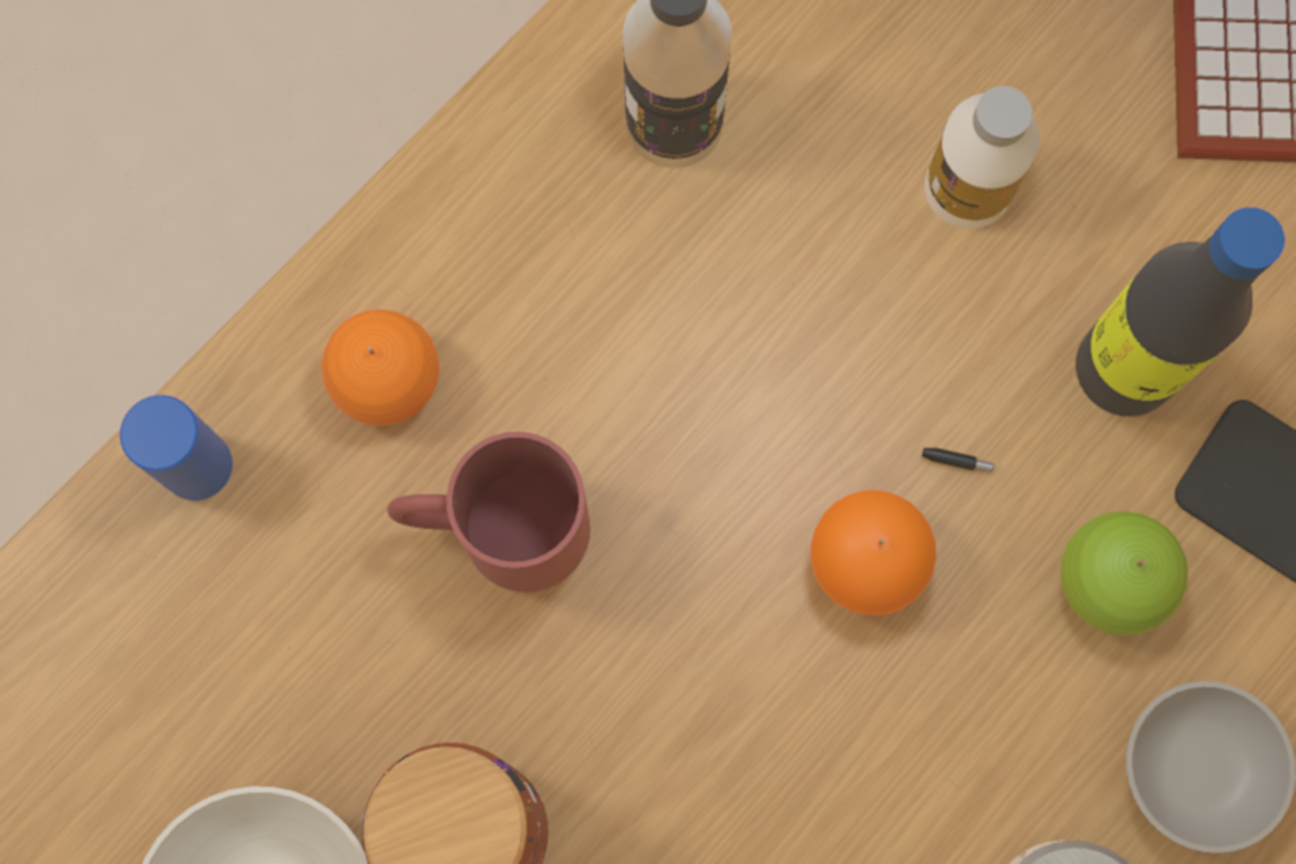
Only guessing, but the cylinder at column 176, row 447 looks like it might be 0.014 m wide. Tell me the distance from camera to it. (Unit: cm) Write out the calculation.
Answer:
Actual size ≈ 3.9 cm
Opposite edges: (150, 475), (201, 421)
Apparent size = √((201 - 150)² + (475 - 421)²) = 74 px
Focal length ≈ 1830 px
Depth = focal length × actual size / apparent size = 1830 × 3.9 / 74 = 96.4 cm
